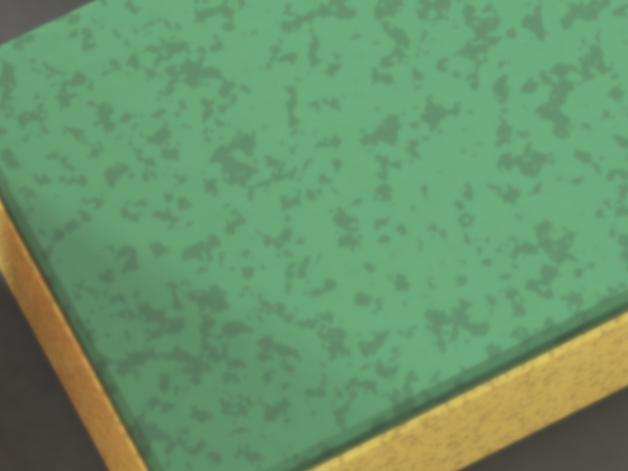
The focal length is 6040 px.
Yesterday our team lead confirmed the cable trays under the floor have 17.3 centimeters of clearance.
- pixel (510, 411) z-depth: 71 centimeters.
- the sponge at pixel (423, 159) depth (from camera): 70 centimeters.
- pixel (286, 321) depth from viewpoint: 69.2 centimeters.
